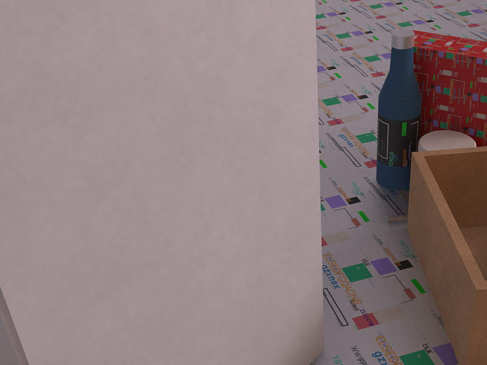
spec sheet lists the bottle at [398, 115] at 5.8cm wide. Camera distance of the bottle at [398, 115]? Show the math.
True size = 5.8 cm (your figure)
Edges: (378, 108), (421, 110)
Apparent size = sqrt((421 - 378)^2 + (110 - 108)^2) = 43 px
Focal length: about 660 px
Depth = focal length * true size / apparent size = 660 * 5.8 / 43 = 89.0 cm
